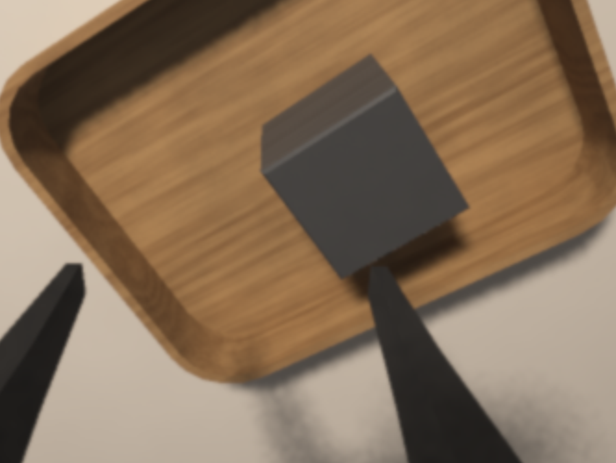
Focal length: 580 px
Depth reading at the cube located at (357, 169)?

21.6 cm

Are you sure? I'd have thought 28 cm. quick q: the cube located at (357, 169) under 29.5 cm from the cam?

yes

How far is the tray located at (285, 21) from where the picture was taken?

24.4 cm

